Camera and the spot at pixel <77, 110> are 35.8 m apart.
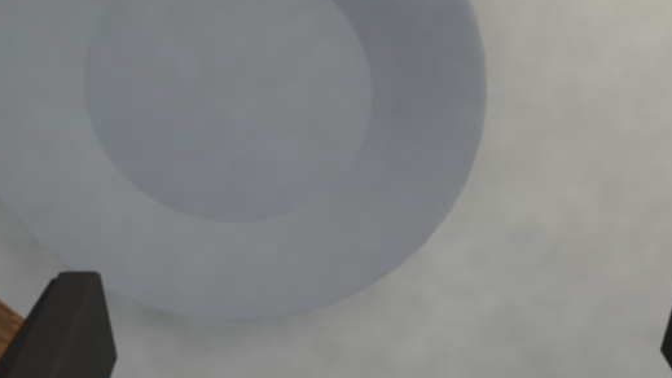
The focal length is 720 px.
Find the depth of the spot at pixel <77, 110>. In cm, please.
That 35.8 m doesn't fit this picture. I'd estimate 35.8 centimetres.
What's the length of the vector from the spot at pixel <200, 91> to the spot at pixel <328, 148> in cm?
approx. 7.2 centimetres
